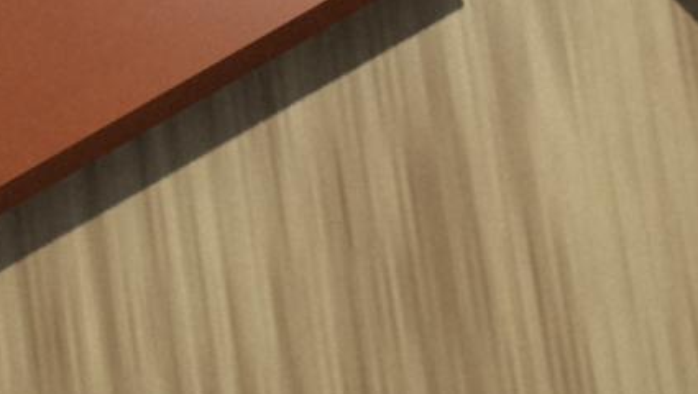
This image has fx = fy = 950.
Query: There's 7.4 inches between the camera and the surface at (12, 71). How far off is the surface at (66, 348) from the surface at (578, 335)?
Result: Measured in 3D, the distance from the surface at (578, 335) to the surface at (66, 348) is 3.8 inches.
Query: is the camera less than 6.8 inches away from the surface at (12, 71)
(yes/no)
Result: no
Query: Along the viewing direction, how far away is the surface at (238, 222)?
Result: The camera is separated from the surface at (238, 222) by 7.2 inches.
